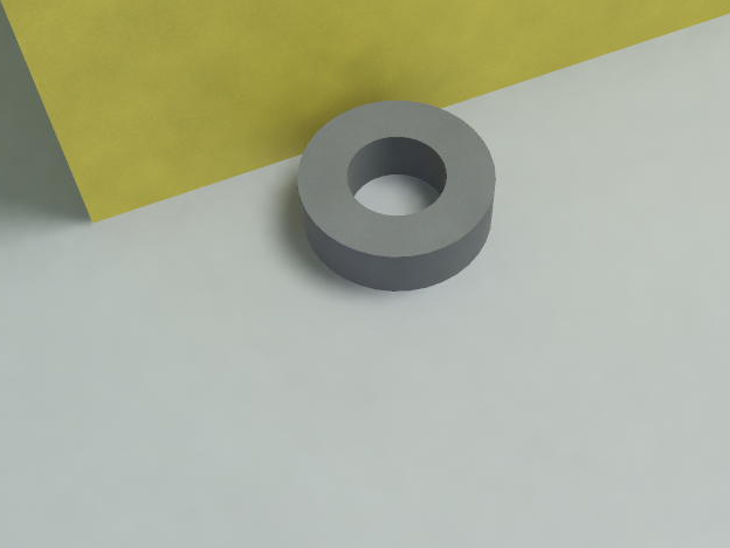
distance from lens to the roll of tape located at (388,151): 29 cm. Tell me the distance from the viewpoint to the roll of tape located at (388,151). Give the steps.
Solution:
Distance ≈ 29.0 cm (as stated)
Answer: 29.0 cm
